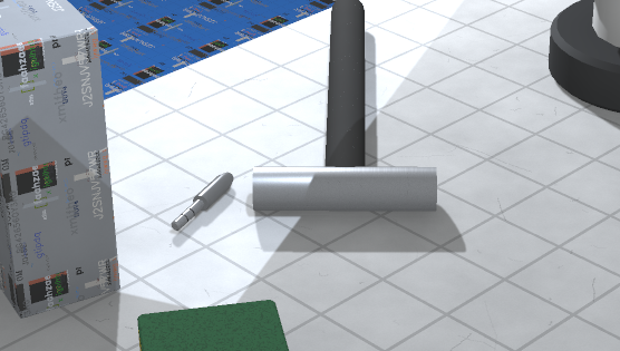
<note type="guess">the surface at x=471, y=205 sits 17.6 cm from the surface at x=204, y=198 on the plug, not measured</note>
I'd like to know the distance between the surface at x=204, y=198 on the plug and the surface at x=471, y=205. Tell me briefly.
It comes to 16.2 cm.
